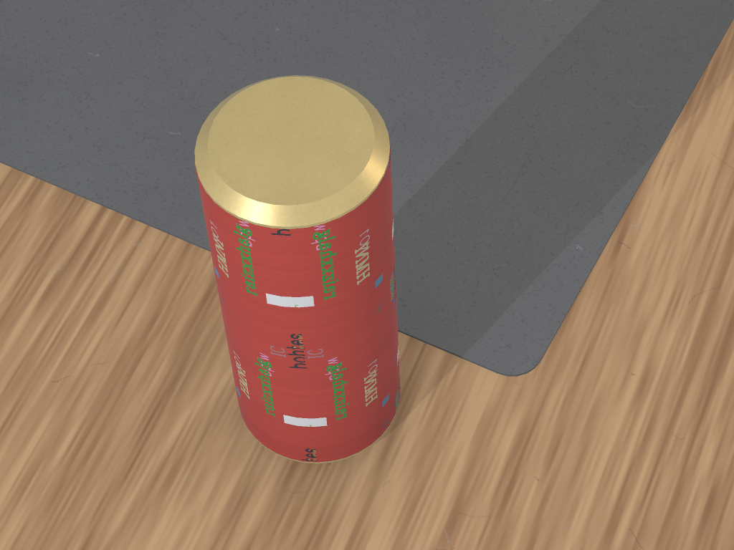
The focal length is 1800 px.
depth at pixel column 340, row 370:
53.2 centimetres
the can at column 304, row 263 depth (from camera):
48.4 centimetres
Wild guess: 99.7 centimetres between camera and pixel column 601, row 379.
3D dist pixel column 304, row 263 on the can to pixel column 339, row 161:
2.9 centimetres
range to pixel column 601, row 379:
59.2 centimetres
